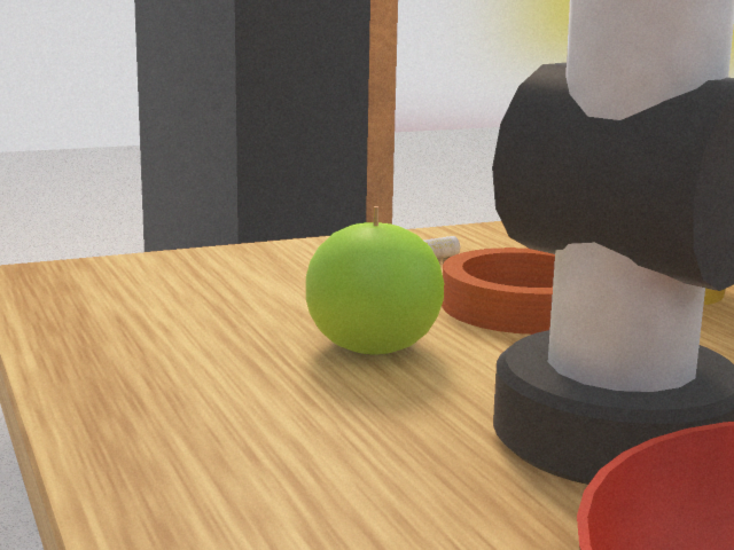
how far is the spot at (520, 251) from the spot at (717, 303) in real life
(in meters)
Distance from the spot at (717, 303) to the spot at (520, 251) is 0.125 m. 0.125 m
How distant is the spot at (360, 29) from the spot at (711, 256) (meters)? 1.165 m
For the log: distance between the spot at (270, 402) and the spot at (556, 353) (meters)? 0.139 m
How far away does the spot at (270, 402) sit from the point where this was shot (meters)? 0.52 m
